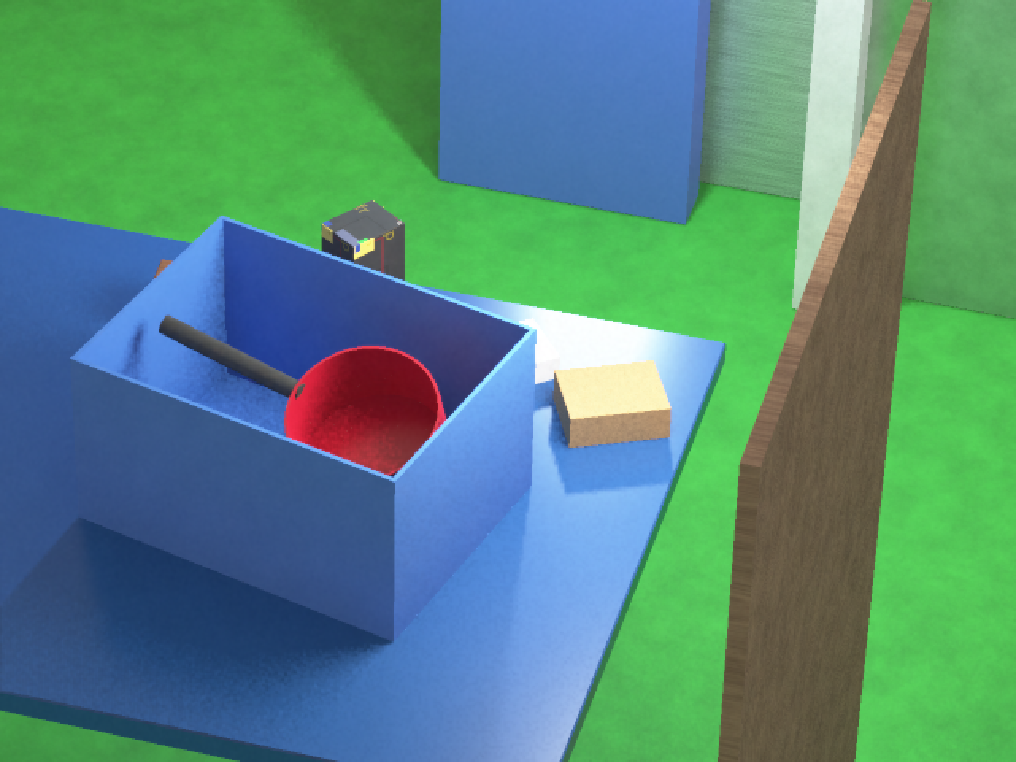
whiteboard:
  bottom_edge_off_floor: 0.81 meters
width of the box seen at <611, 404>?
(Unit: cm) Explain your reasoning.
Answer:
Depth ≈ 471.0 cm
Endpoints: (558, 409), (666, 398)
Apparent size = √((666 − 558)² + (409 − 398)²) = 109 px
Focal length ≈ 4200 px
Physical size = depth × apparent size ÷ focal length = 471.0 × 109 ÷ 4200 = 12.2 cm
